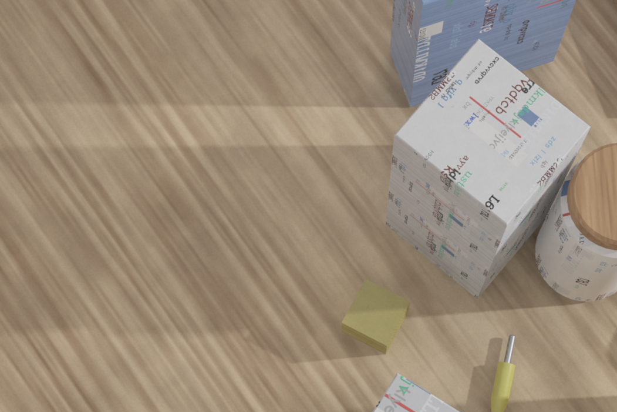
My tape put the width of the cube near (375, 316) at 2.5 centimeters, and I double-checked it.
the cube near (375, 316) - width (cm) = 2.5
